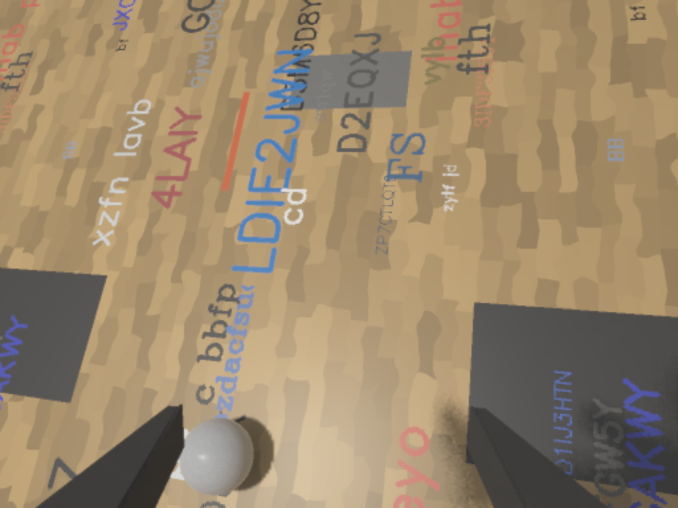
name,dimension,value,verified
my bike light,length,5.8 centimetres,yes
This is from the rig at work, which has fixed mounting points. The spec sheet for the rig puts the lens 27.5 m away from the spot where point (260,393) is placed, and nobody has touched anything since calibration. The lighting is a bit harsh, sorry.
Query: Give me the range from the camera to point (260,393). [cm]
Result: I think there's been a mix-up: it looks like 27.5 centimetres, not 27.5 m.
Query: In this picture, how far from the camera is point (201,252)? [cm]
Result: approximately 31.4 centimetres
